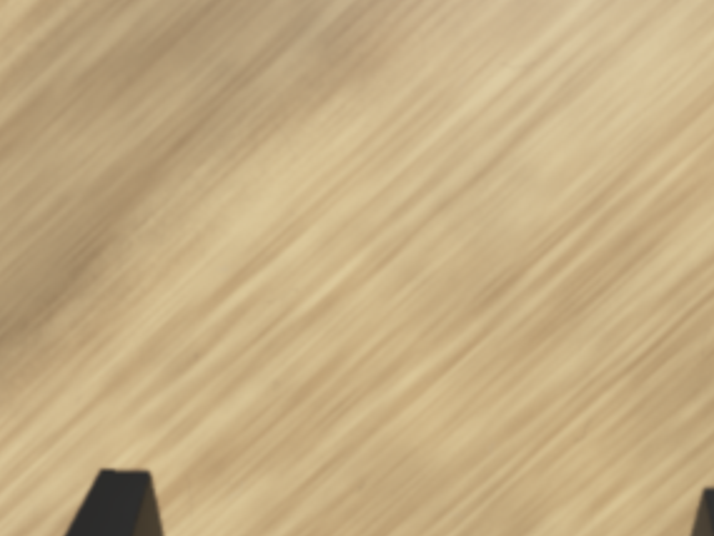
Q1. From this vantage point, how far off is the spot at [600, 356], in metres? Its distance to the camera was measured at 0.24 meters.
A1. 0.24 meters

